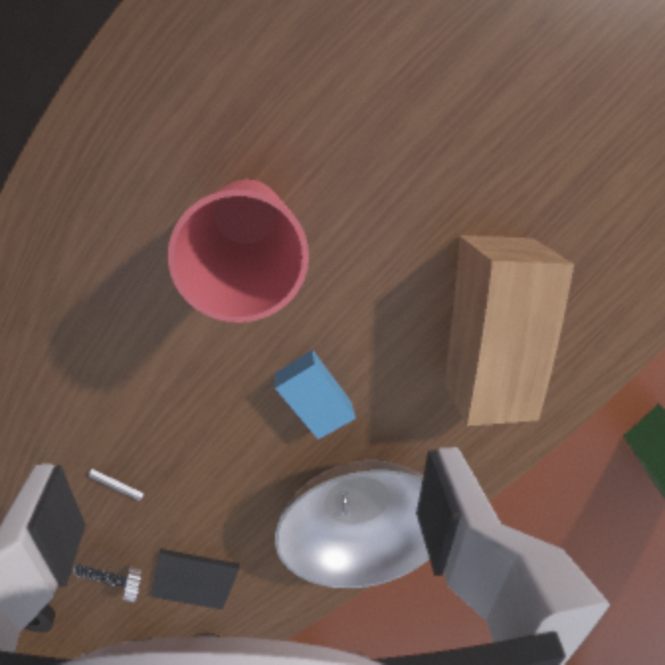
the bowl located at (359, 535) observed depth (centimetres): 47
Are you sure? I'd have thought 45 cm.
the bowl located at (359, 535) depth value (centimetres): 47
